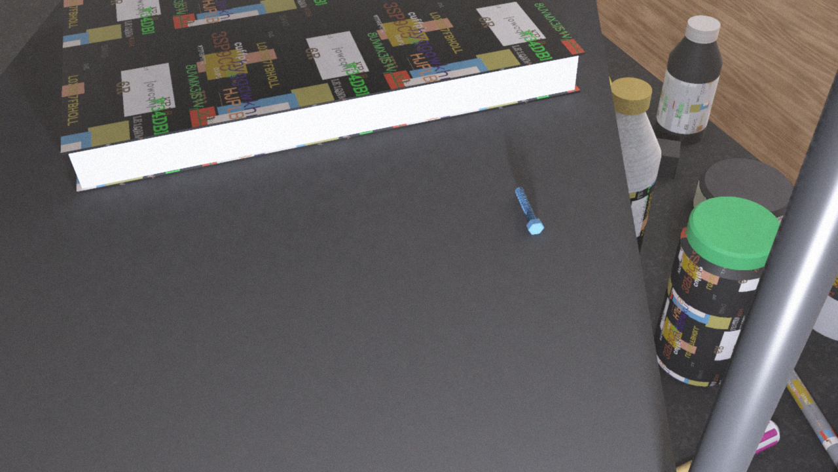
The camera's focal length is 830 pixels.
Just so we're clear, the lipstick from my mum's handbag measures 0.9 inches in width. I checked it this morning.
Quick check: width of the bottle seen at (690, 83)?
2 inches
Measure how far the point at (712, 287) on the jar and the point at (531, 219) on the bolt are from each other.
12.9 inches
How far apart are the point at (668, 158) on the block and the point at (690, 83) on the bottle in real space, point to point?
3 inches
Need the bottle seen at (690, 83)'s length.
5 inches
